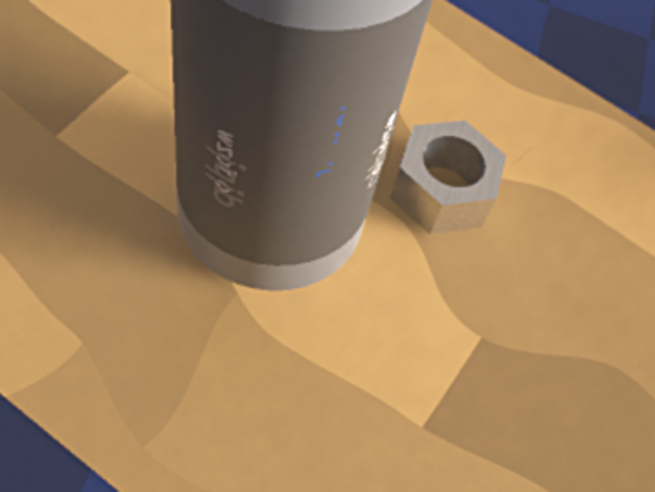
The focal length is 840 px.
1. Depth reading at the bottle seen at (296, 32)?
Somewhere near 16.6 cm.
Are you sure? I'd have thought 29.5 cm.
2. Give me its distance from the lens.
Somewhere near 16.6 cm.
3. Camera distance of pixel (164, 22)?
Estimated at 30.7 cm.
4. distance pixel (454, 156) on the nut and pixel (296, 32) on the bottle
I get 12.7 cm.
